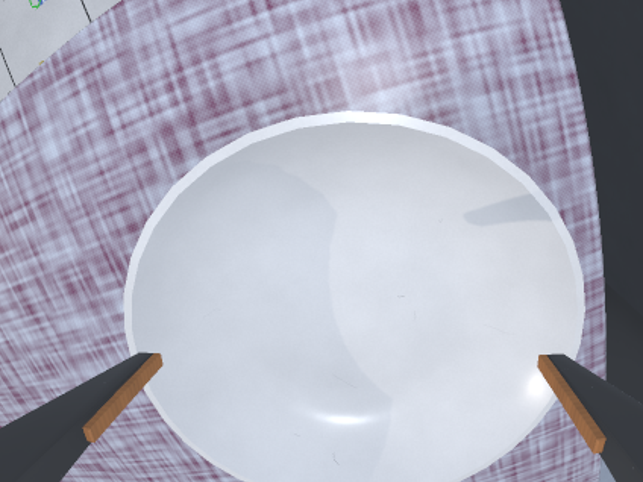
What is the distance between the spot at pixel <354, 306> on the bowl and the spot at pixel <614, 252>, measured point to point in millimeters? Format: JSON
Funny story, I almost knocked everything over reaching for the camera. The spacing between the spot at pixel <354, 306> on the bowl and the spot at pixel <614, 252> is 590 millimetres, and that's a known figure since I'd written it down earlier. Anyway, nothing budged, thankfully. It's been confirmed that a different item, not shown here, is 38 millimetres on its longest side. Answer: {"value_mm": 590}
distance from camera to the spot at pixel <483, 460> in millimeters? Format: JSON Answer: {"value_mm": 180}
